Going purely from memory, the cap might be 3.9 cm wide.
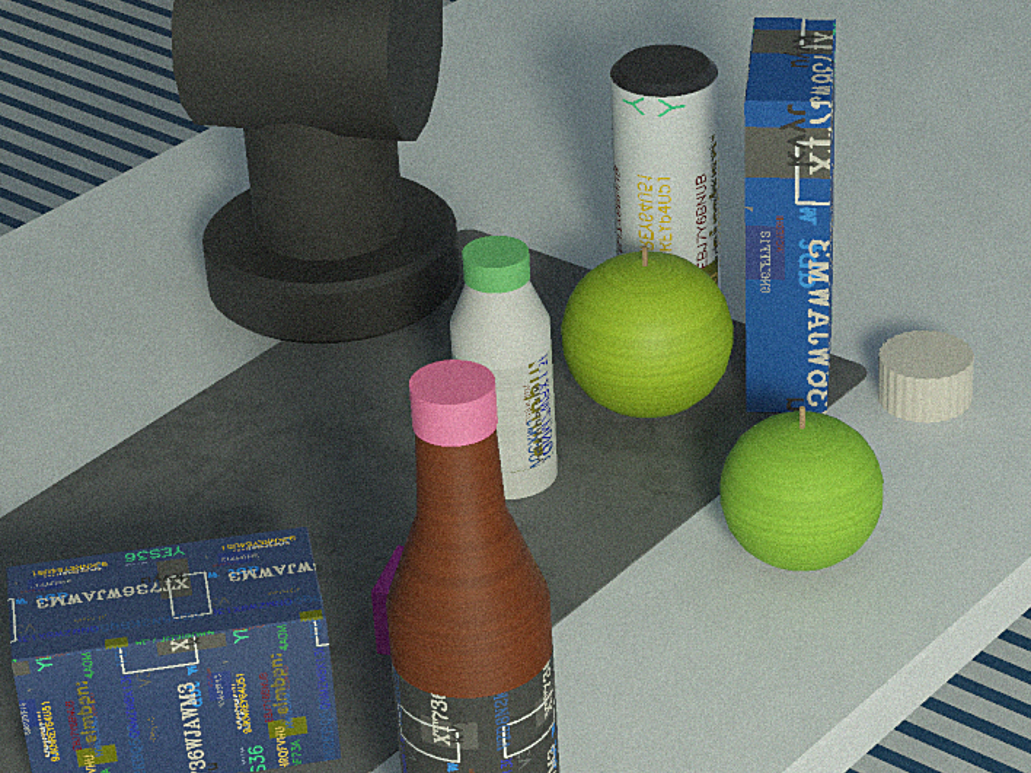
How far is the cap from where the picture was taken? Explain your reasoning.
Physical size ≈ 4.5 cm
Edges: (878, 377), (972, 377)
Apparent size = 972 − 878 = 94 px
Focal length ≈ 2970 px
Depth = focal length × physical size ÷ apparent size = 2970 × 4.5 ÷ 94 = 142.2 cm
